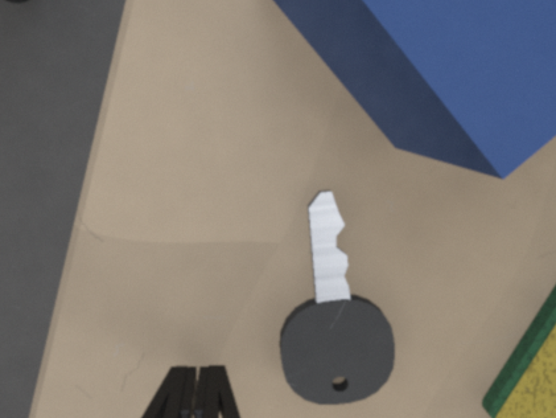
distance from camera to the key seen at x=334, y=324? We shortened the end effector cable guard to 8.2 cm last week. 11.4 cm
